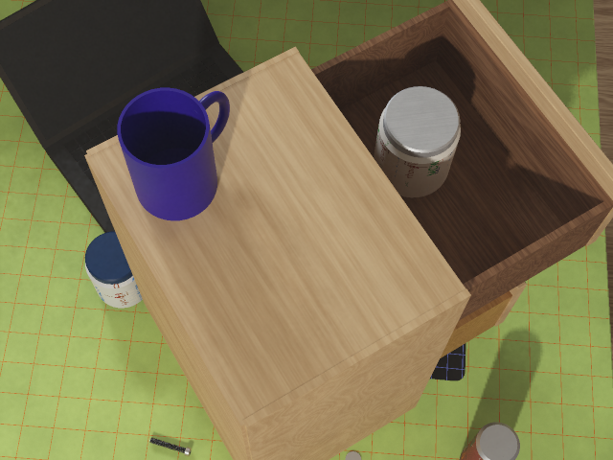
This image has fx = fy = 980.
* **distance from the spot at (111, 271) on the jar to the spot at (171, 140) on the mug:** 15 inches
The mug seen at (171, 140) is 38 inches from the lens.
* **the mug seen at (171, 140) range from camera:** 38 inches
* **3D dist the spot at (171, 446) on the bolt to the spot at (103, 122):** 20 inches
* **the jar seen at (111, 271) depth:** 51 inches
